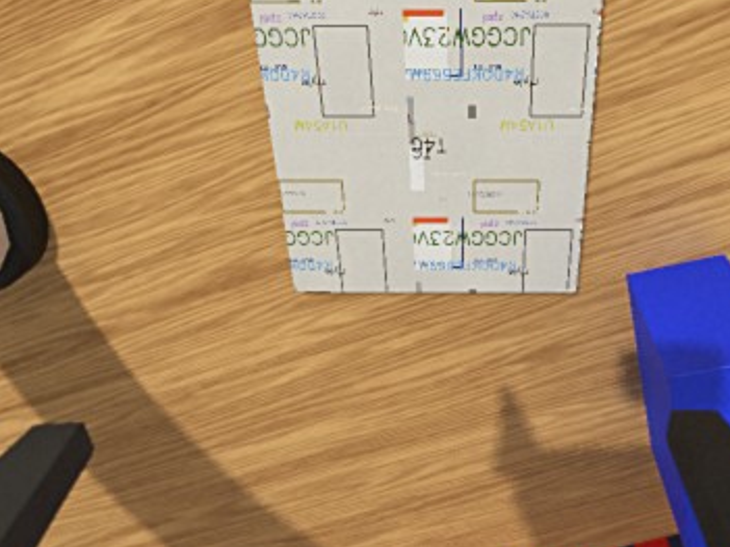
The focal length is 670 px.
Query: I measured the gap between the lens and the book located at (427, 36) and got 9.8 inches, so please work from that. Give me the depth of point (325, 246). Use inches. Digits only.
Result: 11.6
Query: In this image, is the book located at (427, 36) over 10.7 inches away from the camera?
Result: no
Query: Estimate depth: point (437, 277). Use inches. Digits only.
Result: 11.6
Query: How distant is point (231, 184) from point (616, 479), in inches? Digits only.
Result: 9.8
